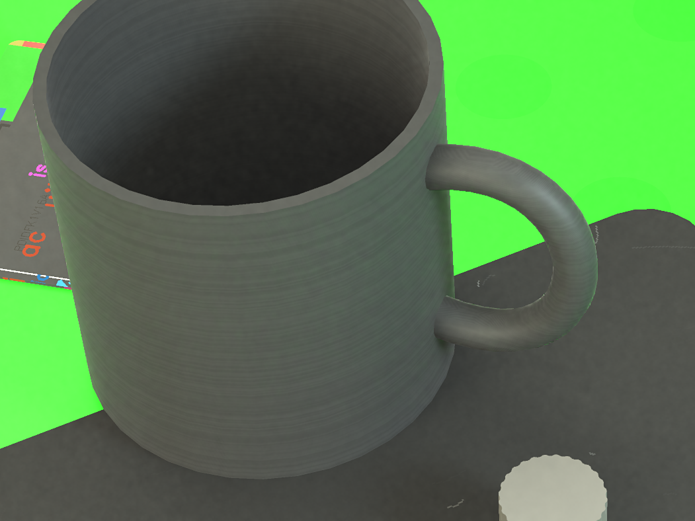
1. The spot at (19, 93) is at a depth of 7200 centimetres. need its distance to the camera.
7200 centimetres can't be right. It looks like about 66.9 centimetres.
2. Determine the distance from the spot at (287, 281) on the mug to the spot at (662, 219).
13.2 centimetres.
